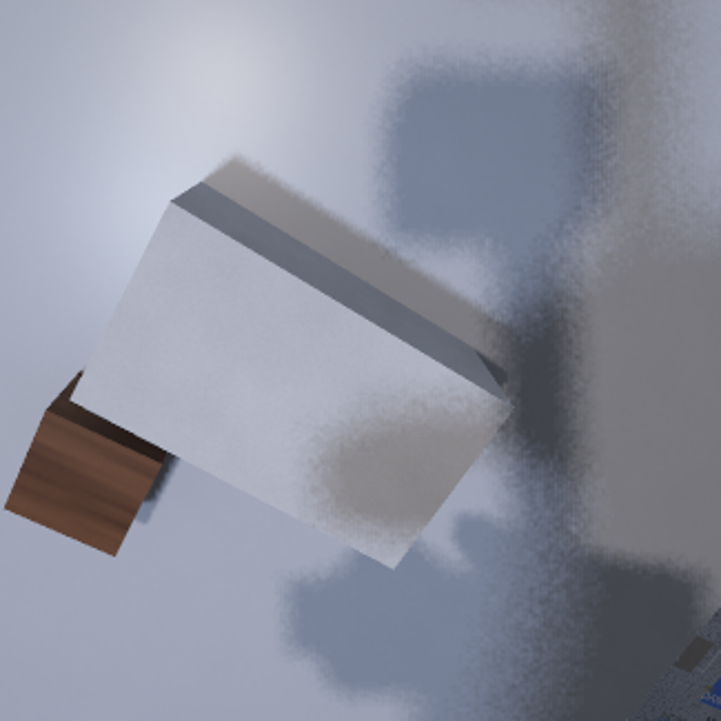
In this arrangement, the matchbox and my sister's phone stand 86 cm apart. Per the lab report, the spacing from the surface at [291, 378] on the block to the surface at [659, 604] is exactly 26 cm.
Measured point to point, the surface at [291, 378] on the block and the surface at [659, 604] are 26 cm apart.
